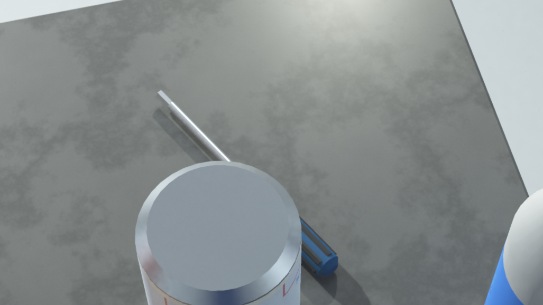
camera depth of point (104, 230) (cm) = 62.3
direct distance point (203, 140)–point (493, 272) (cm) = 16
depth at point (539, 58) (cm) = 171.8
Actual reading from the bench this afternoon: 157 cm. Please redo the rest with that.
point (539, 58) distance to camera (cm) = 157
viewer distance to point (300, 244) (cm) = 36.4
